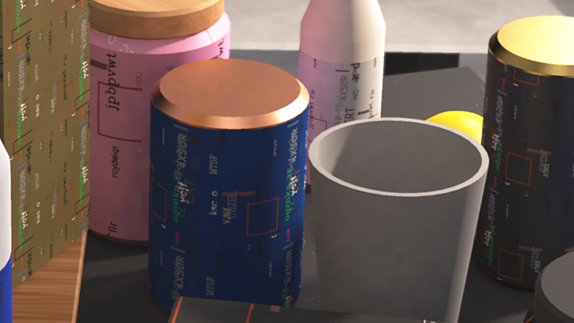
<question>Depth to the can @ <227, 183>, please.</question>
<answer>122 cm</answer>
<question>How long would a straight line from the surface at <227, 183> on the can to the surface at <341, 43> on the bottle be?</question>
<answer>16 cm</answer>
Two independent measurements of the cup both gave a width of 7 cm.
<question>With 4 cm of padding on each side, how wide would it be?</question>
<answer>15 cm</answer>
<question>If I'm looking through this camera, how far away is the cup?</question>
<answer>111 cm</answer>
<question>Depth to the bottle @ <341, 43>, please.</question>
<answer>131 cm</answer>
